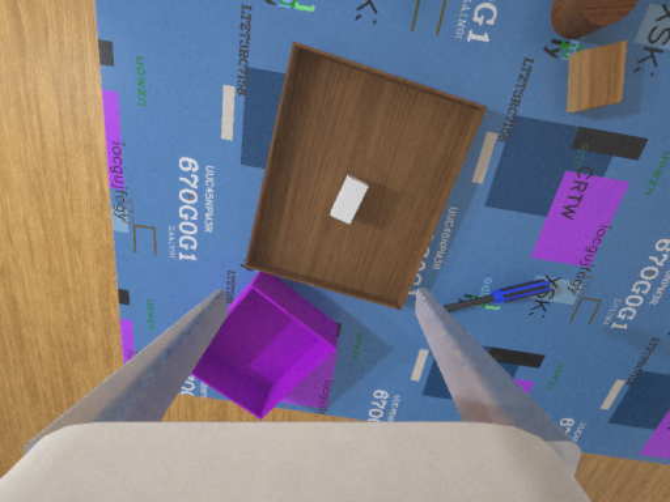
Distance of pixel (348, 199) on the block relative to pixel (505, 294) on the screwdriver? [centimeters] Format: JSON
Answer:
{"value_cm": 22.6}
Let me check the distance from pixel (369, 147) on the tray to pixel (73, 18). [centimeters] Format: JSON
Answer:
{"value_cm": 109.2}
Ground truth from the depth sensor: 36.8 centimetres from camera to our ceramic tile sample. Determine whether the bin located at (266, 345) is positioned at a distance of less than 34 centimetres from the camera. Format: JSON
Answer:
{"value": false}
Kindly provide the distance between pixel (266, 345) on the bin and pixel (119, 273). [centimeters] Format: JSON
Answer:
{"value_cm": 20.9}
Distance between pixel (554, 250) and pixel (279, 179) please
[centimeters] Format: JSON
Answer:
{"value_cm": 33.6}
